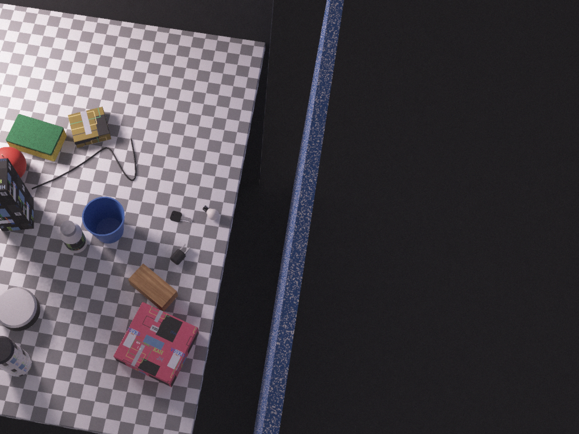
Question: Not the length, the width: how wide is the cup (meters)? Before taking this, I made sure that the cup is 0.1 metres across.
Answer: 0.1 metres

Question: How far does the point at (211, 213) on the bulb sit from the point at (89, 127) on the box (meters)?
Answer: 0.4 metres

